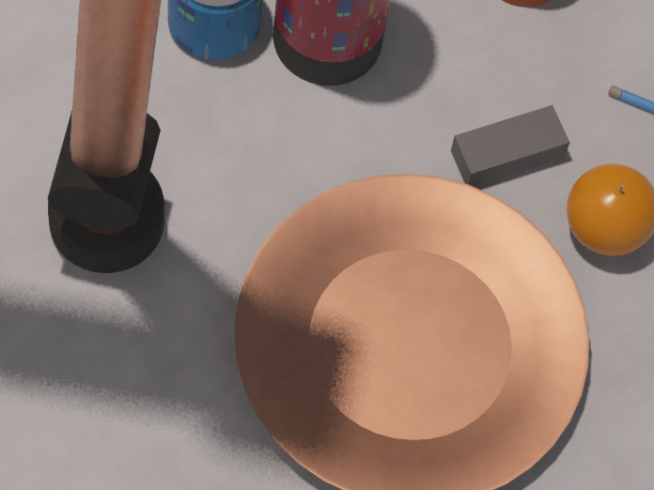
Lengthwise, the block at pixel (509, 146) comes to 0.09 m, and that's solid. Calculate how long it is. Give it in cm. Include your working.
Actual span ≈ 9.0 cm (from the question)
Answer: 9.0 cm
